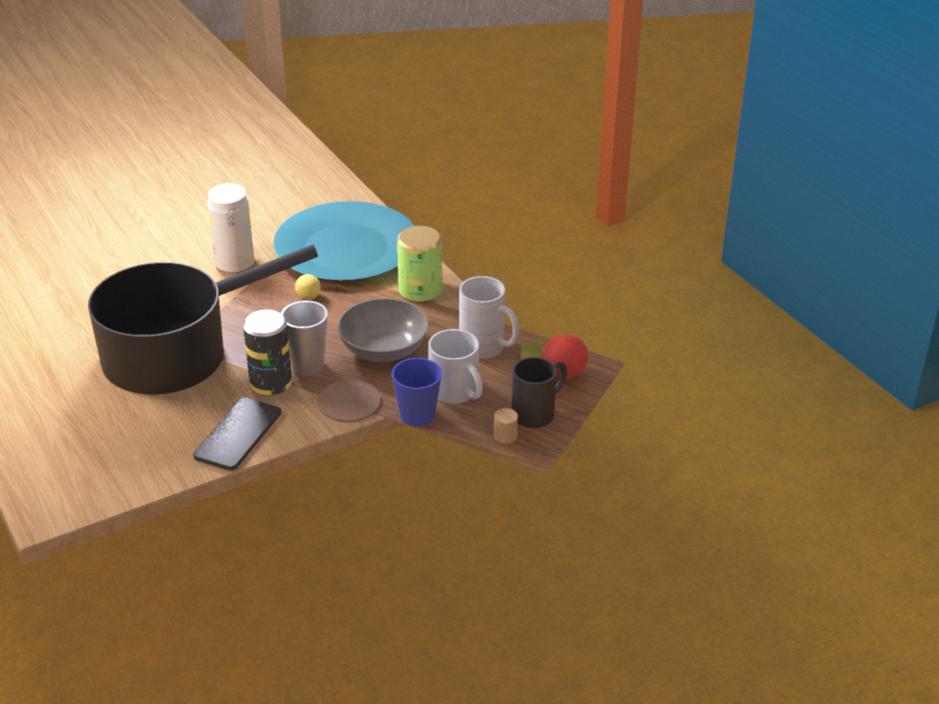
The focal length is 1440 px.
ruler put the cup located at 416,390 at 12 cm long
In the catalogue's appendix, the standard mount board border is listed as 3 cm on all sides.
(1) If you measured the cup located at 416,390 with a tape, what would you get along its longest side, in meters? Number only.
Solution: 0.12
